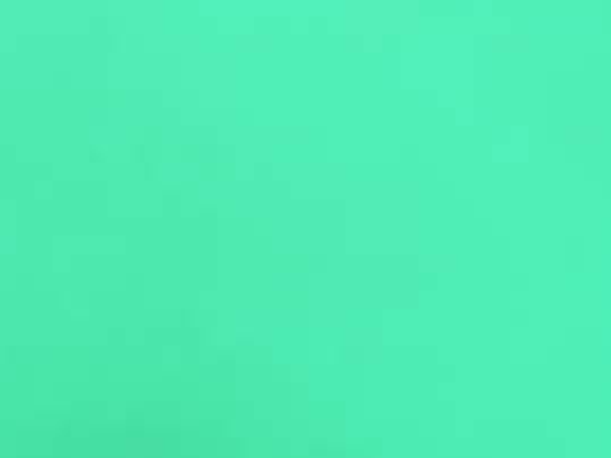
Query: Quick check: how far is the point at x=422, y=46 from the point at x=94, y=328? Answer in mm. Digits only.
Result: 86
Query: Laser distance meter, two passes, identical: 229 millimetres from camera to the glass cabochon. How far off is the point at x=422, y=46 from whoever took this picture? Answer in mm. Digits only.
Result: 266
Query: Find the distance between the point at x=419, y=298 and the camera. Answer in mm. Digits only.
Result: 268
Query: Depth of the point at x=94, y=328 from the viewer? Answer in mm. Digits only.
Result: 262
